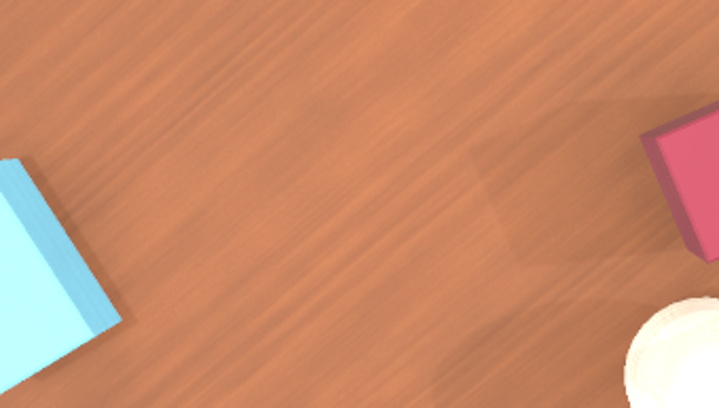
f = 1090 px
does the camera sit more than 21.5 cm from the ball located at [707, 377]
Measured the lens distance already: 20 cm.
no
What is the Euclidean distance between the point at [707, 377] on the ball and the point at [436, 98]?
8.1 cm
